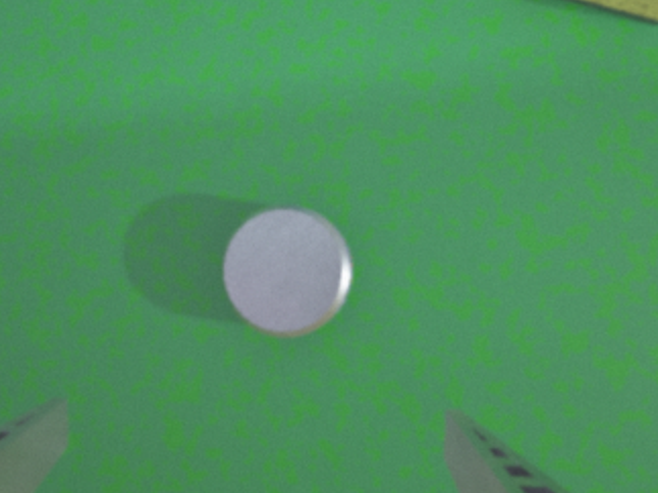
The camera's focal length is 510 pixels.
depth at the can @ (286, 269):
324 millimeters.
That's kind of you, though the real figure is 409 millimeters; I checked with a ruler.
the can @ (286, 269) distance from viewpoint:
409 millimeters.
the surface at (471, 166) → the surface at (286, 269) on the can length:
180 millimeters.
